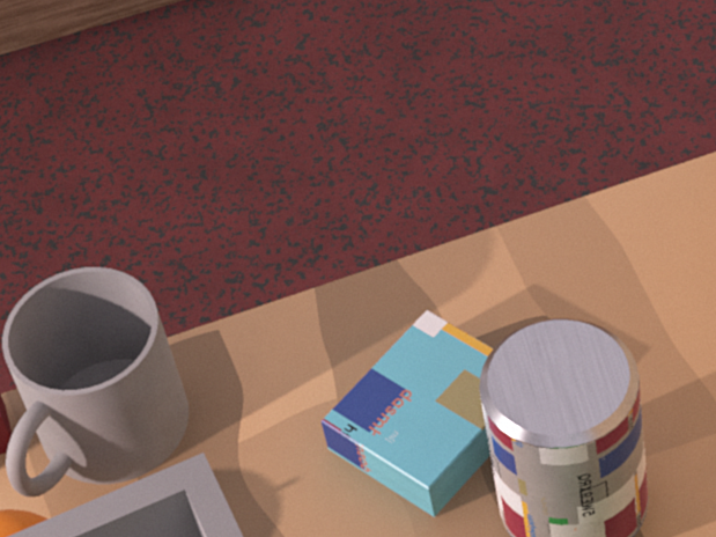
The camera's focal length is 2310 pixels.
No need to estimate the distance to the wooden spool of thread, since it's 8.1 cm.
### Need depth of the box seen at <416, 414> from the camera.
117.9 cm.

